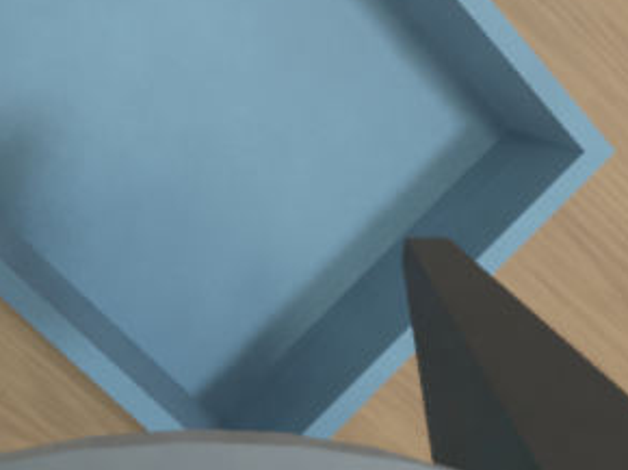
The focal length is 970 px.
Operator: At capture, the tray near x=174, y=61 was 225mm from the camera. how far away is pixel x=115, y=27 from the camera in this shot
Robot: Approx. 219mm
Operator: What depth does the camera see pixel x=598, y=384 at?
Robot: Approx. 100mm
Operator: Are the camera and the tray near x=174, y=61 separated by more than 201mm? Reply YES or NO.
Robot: YES
